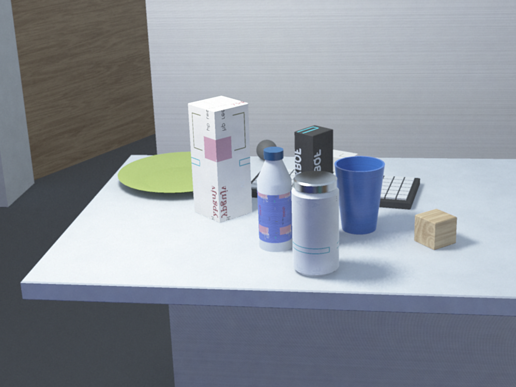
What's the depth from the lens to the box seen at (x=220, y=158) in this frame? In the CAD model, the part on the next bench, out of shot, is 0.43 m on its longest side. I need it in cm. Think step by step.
Real size ≈ 20.7 cm
Opposite edges: (217, 97), (225, 221)
Apparent size = √((225 - 217)² + (221 - 97)²) = 124 px
Focal length ≈ 860 px
Depth = focal length · real size / apparent size = 860 · 20.7 / 124 = 143.6 cm
